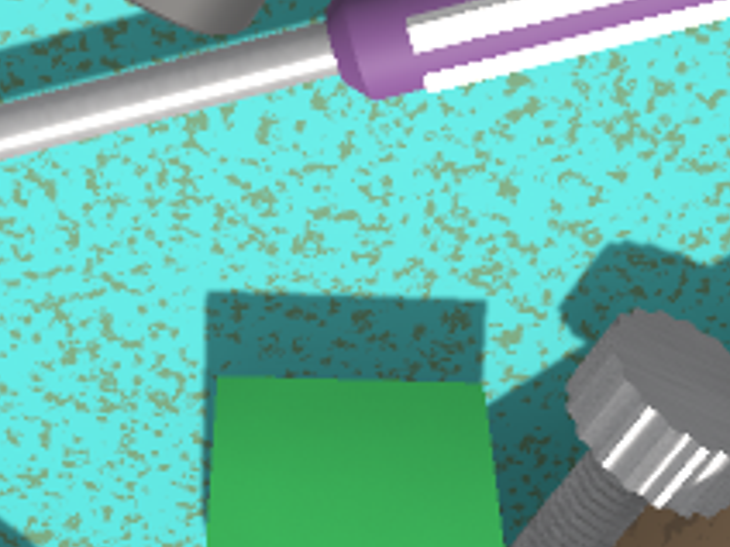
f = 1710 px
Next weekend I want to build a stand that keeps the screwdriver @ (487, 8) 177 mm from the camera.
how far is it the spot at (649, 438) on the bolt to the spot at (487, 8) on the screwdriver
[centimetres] About 6.6 cm
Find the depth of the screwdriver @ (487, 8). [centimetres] About 20 cm
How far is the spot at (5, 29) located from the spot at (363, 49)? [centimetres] About 4.8 cm
